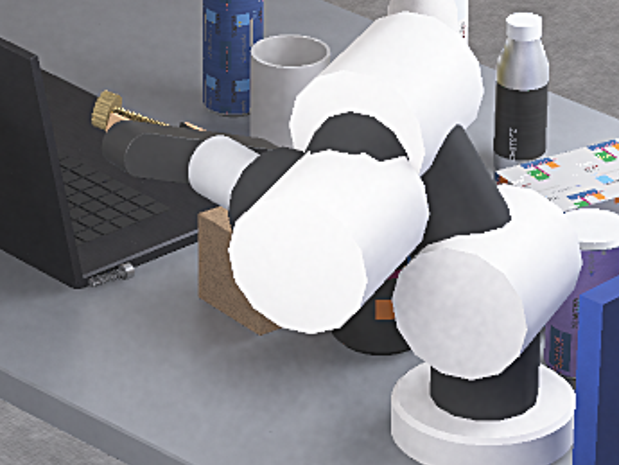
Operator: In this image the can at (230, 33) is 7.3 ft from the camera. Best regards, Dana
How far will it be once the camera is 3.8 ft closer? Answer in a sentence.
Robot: That comes to 3.5 ft.
